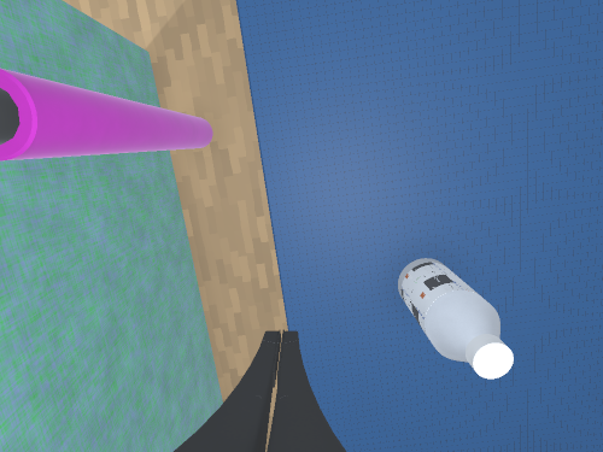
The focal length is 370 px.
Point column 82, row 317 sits 61.1 cm from the camera.
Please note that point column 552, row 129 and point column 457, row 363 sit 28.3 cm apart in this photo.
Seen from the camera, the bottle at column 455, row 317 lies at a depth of 30.5 cm.
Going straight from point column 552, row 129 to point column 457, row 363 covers 28.3 cm.
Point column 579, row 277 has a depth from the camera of 42.7 cm.
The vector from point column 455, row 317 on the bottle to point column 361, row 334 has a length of 15.5 cm.
